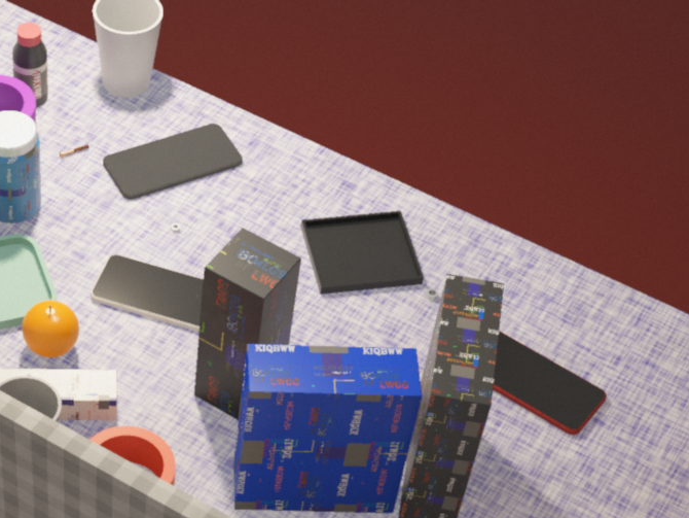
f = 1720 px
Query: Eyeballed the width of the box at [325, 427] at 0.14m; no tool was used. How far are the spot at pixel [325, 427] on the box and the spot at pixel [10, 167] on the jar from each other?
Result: That's roughly 0.52m.
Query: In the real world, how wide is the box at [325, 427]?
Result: I'd say 0.17m.
